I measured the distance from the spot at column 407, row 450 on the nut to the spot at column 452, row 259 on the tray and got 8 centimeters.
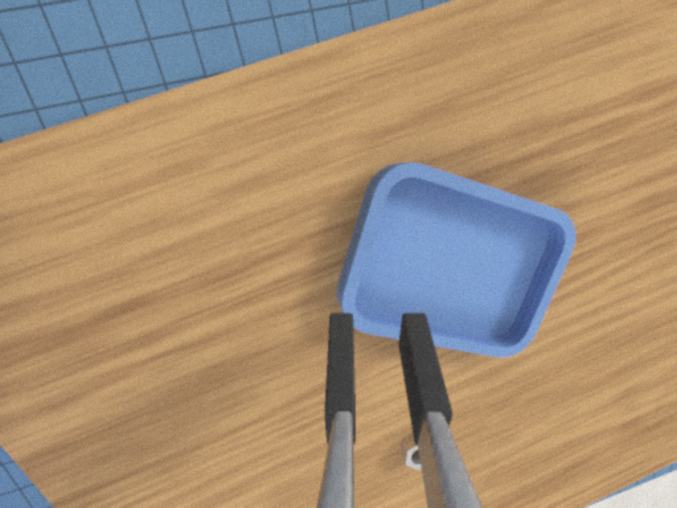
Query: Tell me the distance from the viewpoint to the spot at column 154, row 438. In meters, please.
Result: Around 0.119 metres.
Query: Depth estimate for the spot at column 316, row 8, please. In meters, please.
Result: Around 0.096 metres.
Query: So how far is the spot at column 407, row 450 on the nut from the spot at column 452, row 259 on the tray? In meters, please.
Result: 0.08 metres.
